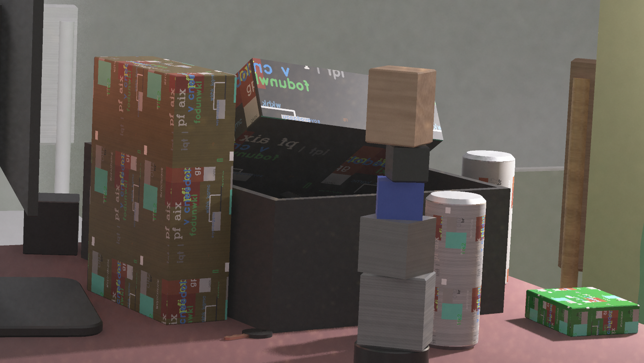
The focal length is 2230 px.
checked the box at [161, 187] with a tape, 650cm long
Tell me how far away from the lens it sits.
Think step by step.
650cm can't be right, so I'll go by the picture.
Actual size: about 24.8 cm
Edge pixels: (157, 321), (165, 59)
Apparent size = sqrt((165 - 157)^2 + (321 - 59)^2) = 262 px
Depth = focal length * actual size / apparent size = 2230 * 24.8 / 262 = 211.1 cm
